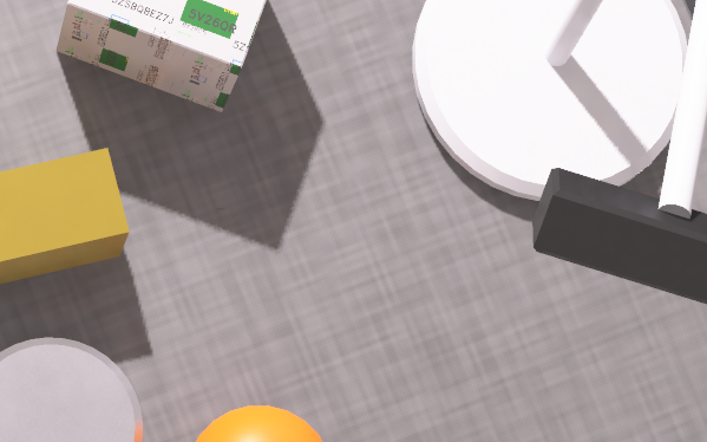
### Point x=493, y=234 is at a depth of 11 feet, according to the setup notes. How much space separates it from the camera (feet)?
11 feet

